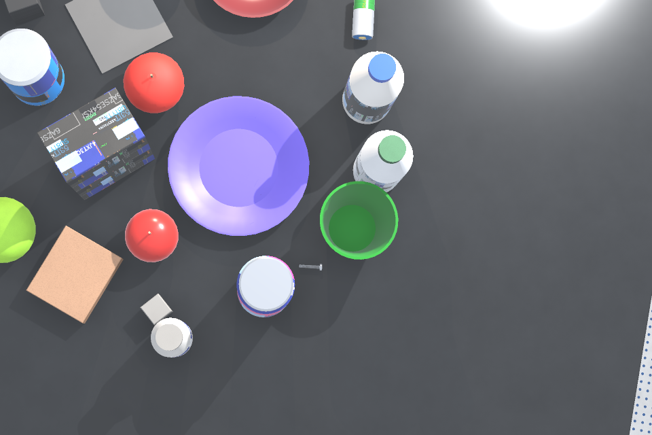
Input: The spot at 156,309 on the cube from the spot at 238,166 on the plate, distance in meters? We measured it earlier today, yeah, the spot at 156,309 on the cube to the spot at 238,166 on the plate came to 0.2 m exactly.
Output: 0.2 m
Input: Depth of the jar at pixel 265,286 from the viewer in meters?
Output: about 1.38 m
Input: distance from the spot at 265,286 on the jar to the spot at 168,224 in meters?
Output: about 0.17 m
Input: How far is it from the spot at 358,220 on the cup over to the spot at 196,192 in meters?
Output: about 0.2 m
